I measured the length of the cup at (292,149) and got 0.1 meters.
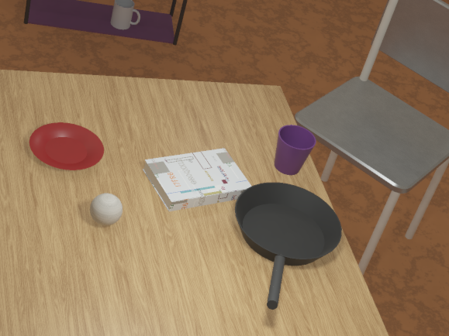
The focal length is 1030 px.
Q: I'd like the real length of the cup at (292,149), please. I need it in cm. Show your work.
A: Actual size: about 10.0 cm (given)
So the length is 10.0 cm.
